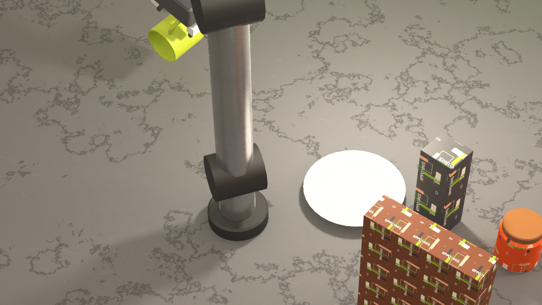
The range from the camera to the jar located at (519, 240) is 1.76 m.
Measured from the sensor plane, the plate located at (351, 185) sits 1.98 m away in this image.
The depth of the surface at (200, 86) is 2.2 m.
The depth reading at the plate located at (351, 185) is 1.98 m.
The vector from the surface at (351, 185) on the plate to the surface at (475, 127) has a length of 0.31 m.
